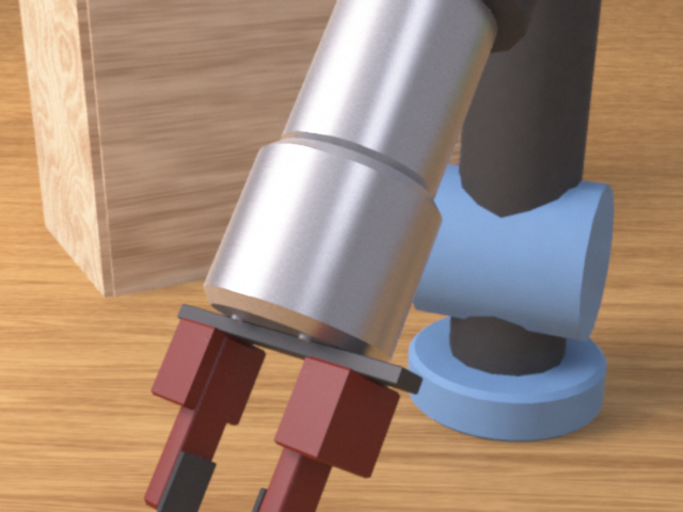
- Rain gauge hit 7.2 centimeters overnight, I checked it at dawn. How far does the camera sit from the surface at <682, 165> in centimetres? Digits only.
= 123
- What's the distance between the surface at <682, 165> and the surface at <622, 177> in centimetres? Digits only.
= 9.8
